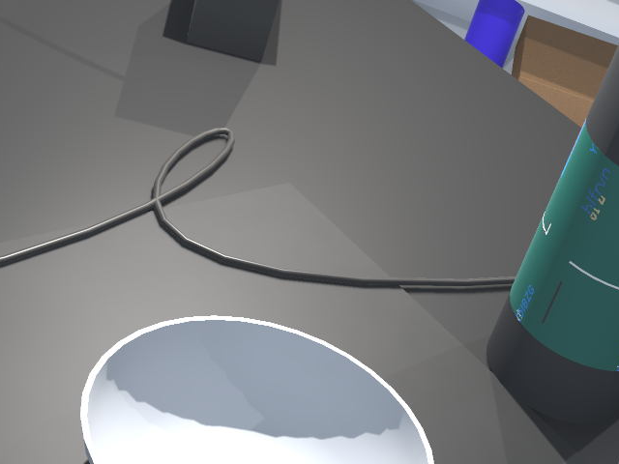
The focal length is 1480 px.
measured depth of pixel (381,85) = 108.6 cm
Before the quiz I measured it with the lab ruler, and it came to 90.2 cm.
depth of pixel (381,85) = 90.2 cm
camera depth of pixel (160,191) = 73.2 cm
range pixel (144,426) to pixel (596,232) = 20.7 cm
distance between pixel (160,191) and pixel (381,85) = 21.8 cm
